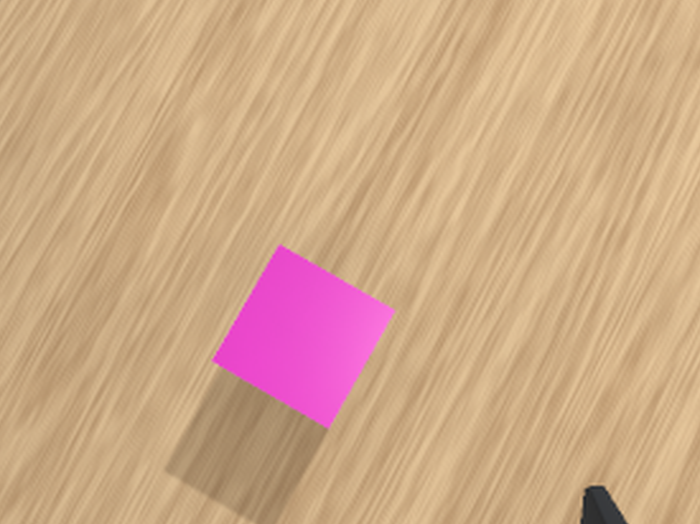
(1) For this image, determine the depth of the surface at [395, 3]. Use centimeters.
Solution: It's 34 cm away.
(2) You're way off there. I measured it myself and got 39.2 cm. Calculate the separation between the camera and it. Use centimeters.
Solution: From what you told me, 39.2 cm.
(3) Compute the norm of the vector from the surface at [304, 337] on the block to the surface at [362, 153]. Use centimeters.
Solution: Straight line: 9.7 cm.
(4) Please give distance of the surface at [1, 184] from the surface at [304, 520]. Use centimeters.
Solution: It comes to 19.8 cm.
